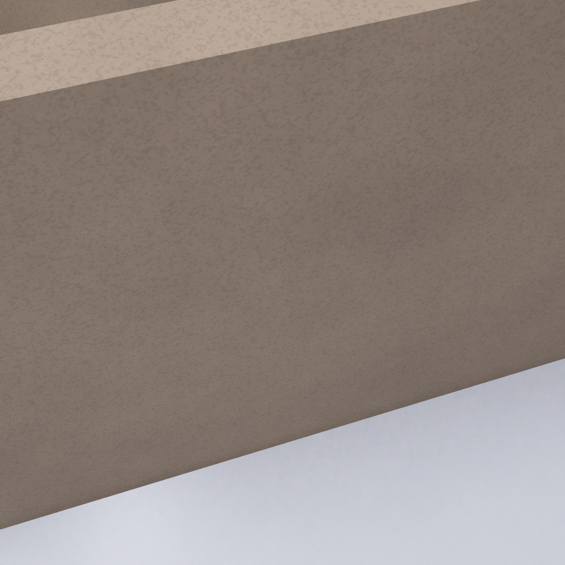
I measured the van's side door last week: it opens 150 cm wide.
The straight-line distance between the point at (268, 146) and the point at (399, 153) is 3 cm.
